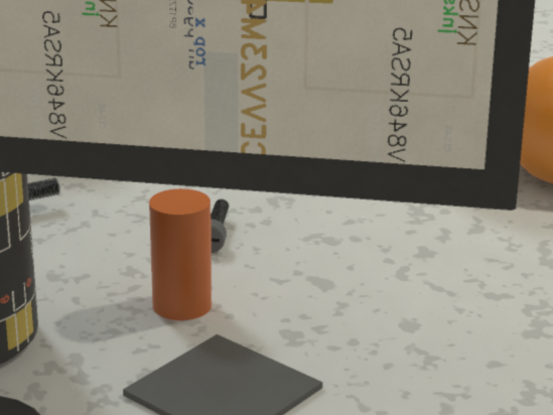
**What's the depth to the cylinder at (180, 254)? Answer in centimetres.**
roughly 57.4 centimeters

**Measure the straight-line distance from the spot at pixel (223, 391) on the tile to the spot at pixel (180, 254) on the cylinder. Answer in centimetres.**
roughly 7.2 centimeters

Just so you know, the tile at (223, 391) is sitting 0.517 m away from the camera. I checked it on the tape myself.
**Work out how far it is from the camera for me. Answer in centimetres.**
51.7 centimeters

